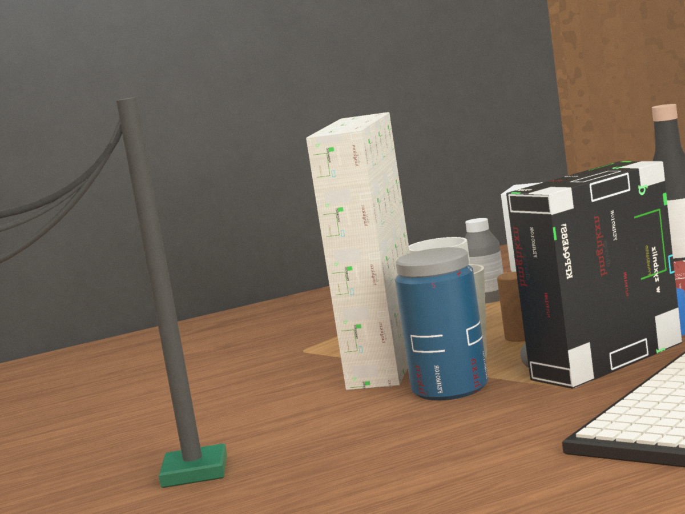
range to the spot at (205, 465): 46 inches
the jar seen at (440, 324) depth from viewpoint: 50 inches
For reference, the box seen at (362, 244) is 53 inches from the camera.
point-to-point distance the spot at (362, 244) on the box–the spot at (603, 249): 10 inches
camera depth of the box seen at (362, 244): 53 inches
